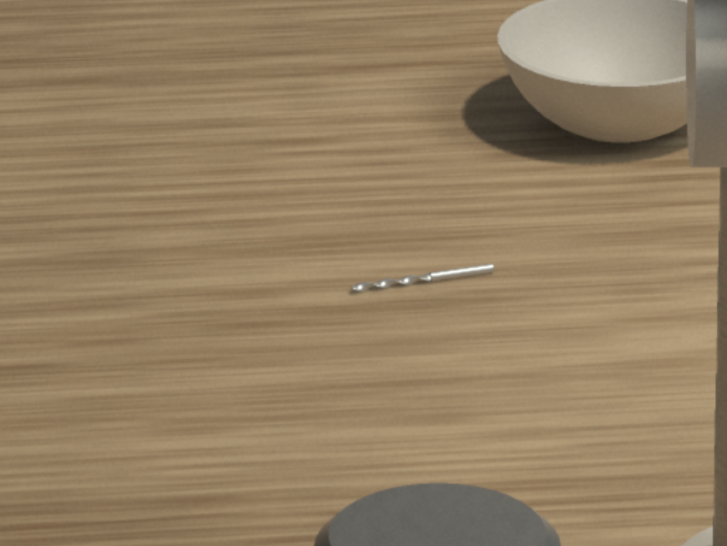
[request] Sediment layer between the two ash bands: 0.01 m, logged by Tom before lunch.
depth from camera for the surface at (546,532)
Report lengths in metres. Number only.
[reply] 1.4
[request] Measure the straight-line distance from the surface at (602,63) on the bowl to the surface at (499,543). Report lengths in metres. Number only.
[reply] 0.6
